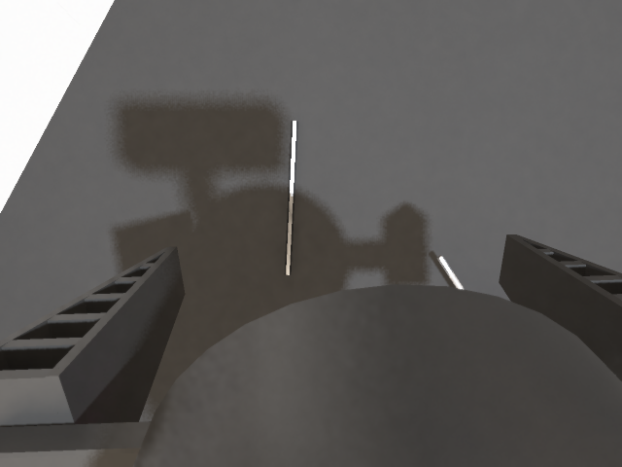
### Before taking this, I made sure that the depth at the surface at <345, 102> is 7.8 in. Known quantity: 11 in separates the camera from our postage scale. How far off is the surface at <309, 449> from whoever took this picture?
1.2 in.

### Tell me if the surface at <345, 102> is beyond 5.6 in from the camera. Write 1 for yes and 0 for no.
1

